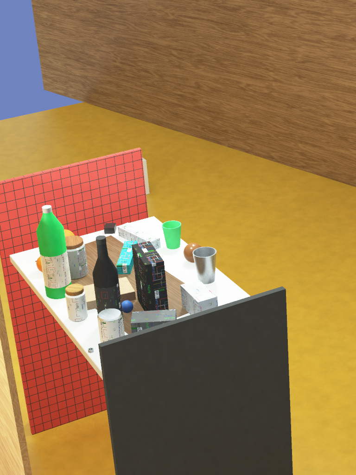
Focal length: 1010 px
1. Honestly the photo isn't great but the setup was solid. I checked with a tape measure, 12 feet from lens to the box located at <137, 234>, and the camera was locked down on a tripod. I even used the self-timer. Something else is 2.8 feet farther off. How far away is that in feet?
14.8
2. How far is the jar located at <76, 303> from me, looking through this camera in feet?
10.4
